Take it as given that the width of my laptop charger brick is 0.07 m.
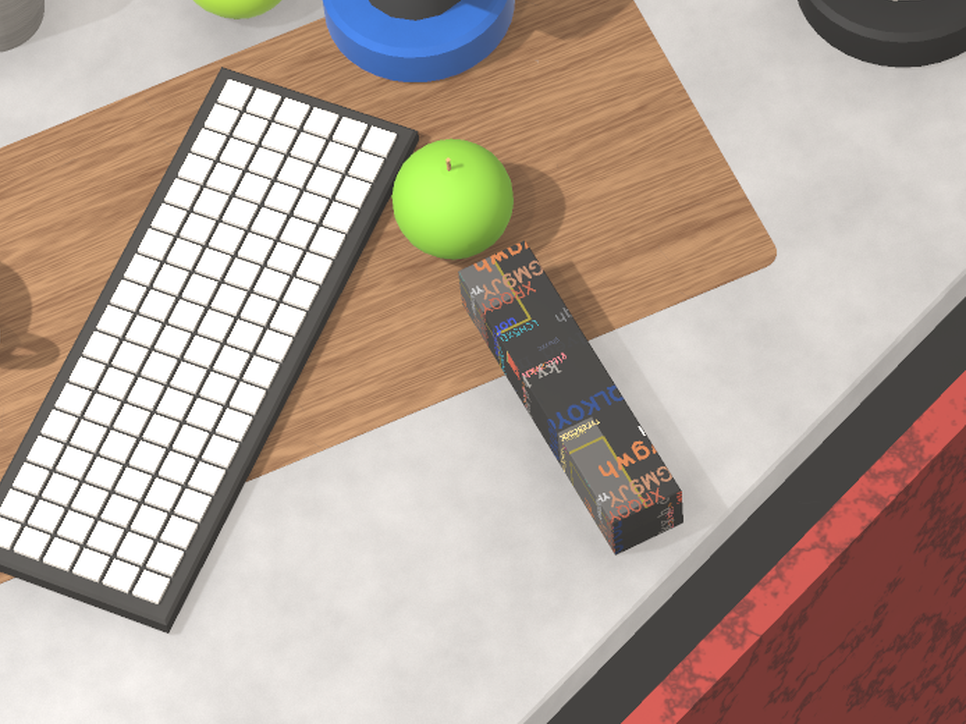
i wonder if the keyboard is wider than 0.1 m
Yes
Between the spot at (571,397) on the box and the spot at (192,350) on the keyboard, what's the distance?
0.23 m
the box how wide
0.05 m
